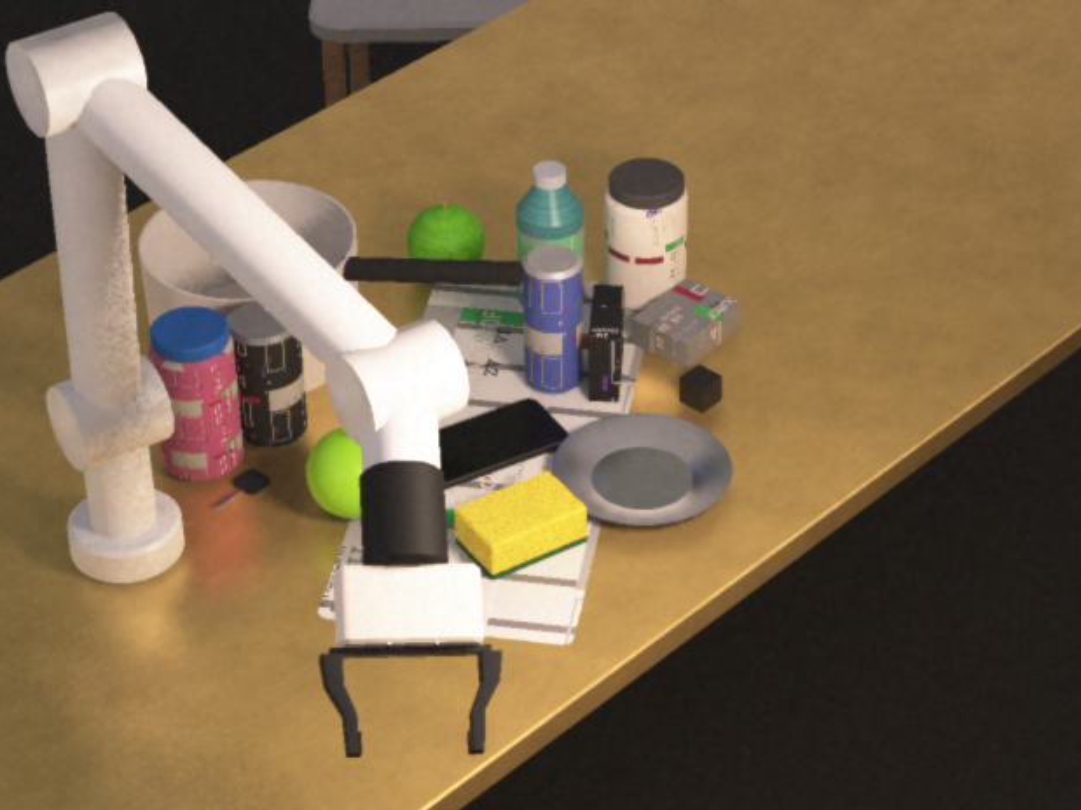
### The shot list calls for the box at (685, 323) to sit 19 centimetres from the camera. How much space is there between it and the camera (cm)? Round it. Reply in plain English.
256 centimetres or so.

